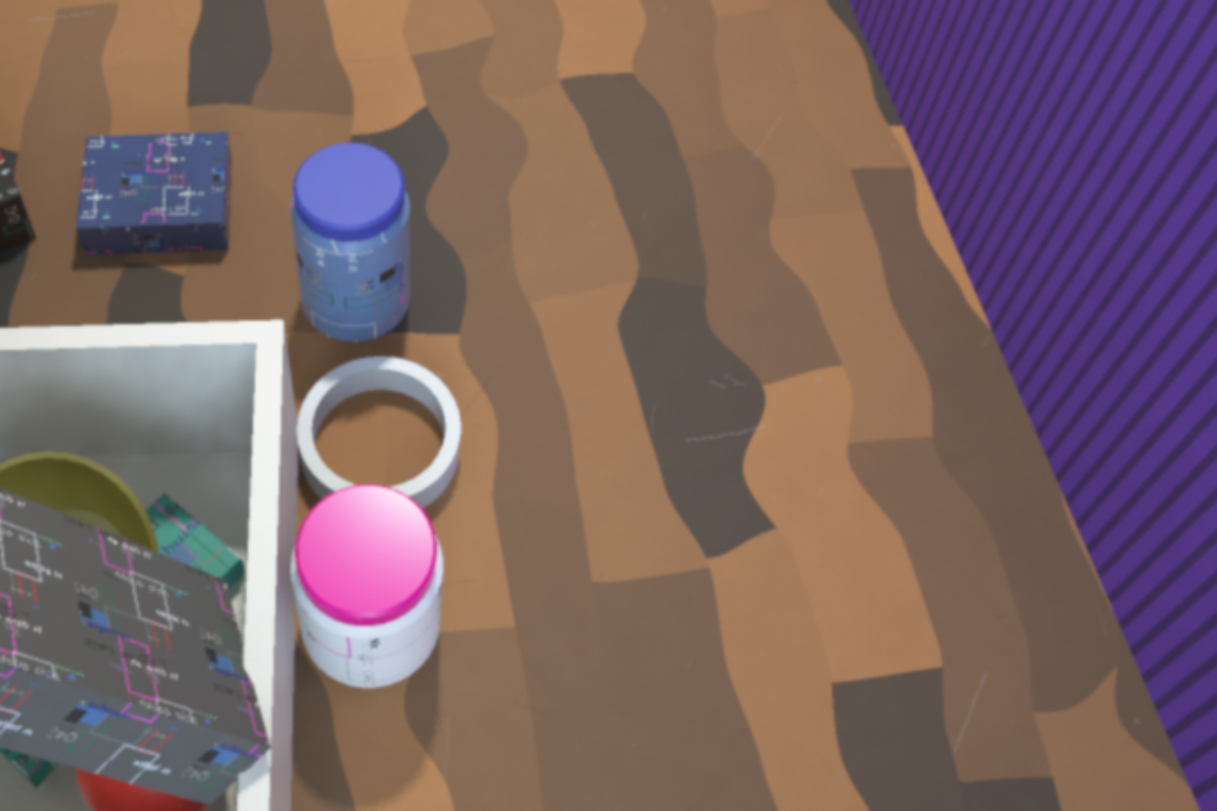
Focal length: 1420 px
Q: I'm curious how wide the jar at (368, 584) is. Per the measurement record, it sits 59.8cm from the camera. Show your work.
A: Depth ≈ 59.8 cm (given)
Opposite edges: (293, 585), (440, 585)
Size in pixels = 440 - 293 = 147 px
True size = depth · size in pixels / focal length = 59.8 · 147 / 1420 = 6.2 cm
